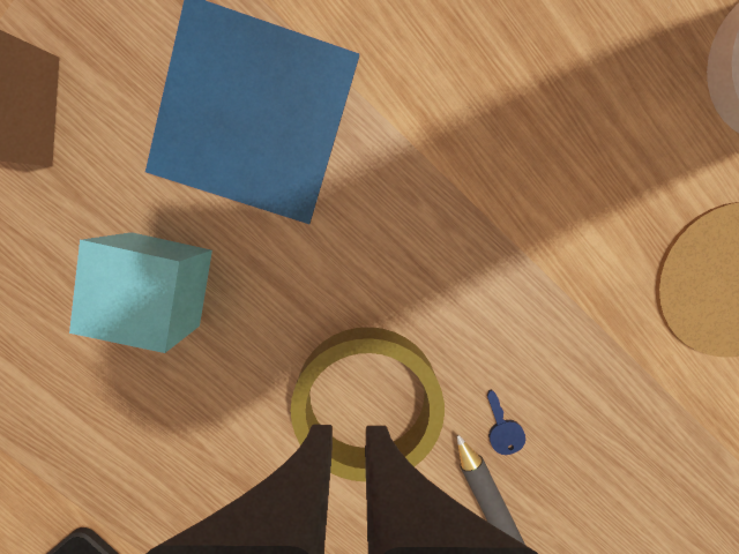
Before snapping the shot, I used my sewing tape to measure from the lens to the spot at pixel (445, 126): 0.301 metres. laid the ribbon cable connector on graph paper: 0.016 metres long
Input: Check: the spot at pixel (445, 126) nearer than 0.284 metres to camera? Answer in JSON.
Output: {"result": false}
